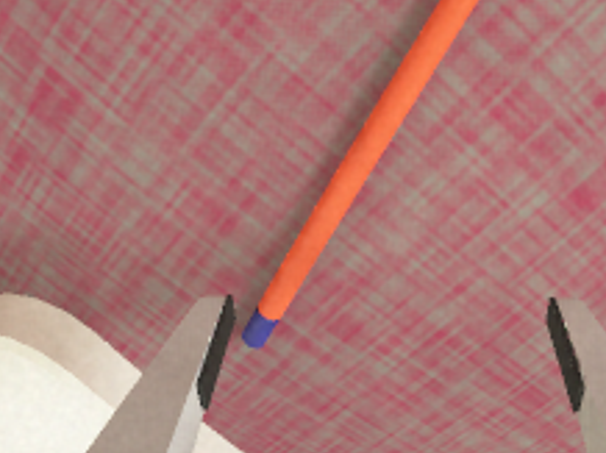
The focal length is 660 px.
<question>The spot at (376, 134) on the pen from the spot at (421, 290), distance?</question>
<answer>0.051 metres</answer>
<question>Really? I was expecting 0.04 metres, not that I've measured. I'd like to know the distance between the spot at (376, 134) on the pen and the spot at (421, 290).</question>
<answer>0.051 metres</answer>
